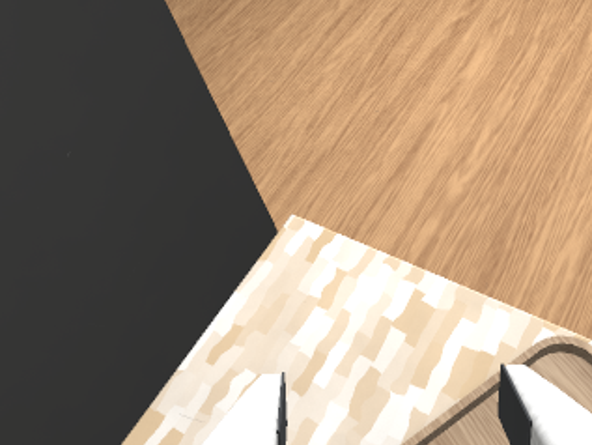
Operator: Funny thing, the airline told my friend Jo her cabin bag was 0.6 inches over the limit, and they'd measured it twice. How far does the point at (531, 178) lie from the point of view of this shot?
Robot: Approximately 46.3 inches.
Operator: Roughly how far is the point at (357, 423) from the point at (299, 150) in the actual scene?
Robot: 42.1 inches
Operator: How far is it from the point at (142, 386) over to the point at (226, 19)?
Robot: Around 60 inches, point to point.
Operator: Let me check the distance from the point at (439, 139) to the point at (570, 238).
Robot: It's about 14.2 inches.
